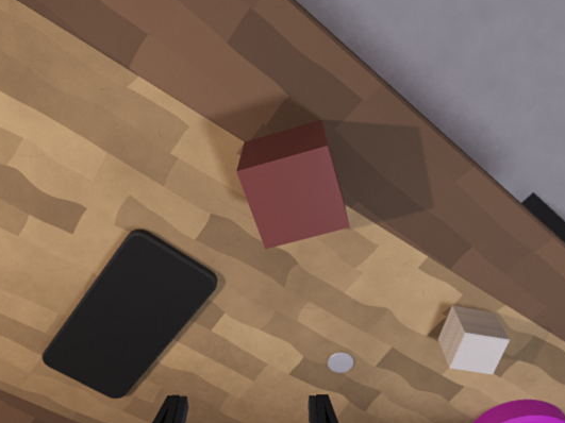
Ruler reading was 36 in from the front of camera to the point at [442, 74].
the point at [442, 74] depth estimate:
36 in
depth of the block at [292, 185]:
9.8 in
